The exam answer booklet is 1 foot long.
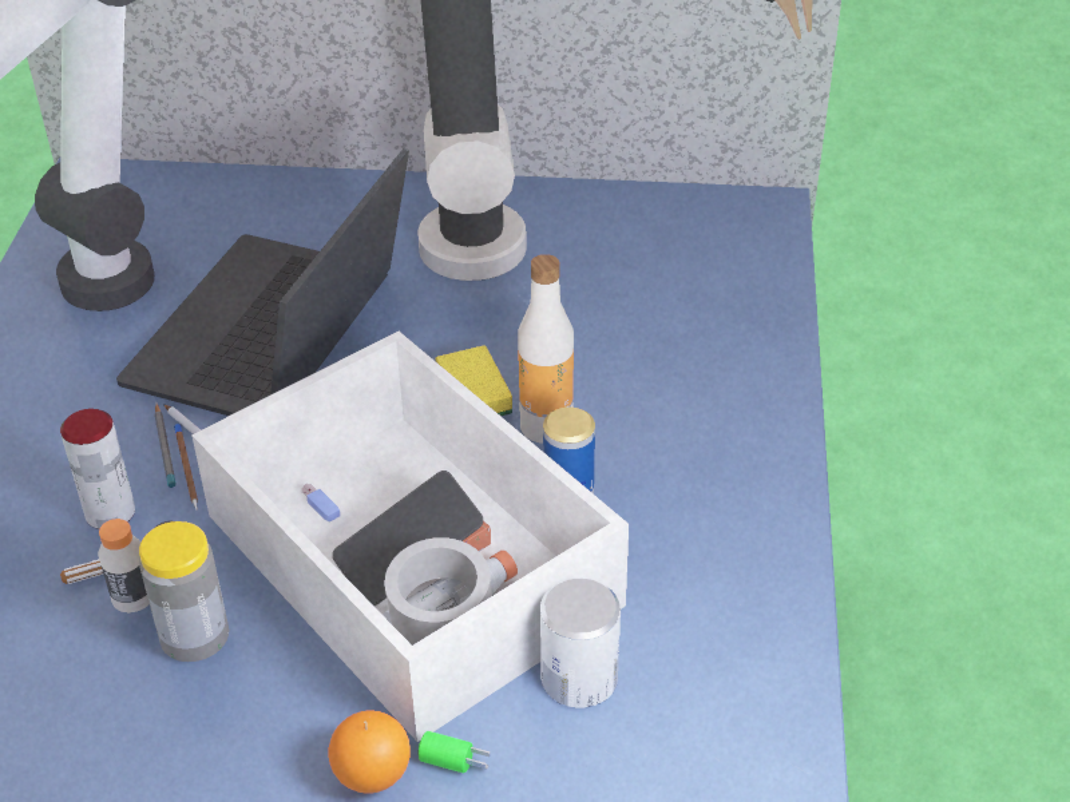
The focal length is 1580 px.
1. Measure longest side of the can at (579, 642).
0.4 feet
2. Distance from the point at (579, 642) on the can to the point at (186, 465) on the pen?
1.8 feet
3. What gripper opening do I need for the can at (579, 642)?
0.2 feet
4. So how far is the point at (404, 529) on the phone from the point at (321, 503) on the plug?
0.4 feet
